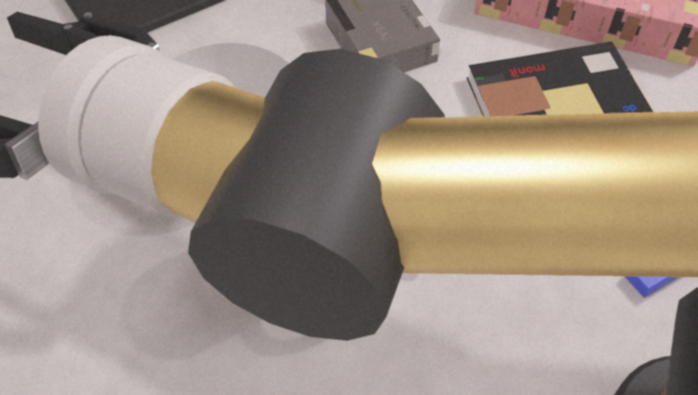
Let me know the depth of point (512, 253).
Around 30.9 centimeters.

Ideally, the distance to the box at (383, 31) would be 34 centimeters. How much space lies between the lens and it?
Around 73 centimeters.

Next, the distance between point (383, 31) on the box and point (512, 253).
Around 45.6 centimeters.

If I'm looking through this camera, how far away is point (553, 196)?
Around 29.6 centimeters.

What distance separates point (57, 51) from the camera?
Around 46.7 centimeters.

